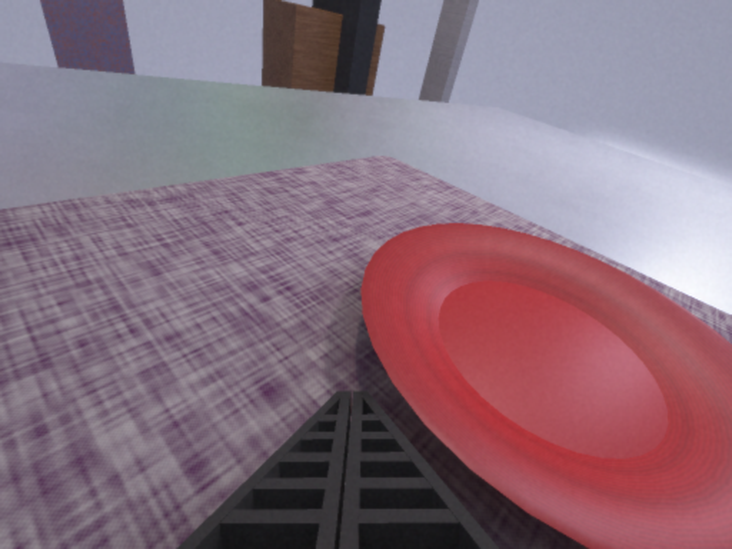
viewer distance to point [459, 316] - 164 mm.
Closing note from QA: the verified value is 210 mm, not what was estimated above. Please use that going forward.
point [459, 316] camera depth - 210 mm.
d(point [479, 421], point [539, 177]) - 497 mm.
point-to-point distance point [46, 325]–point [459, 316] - 206 mm.
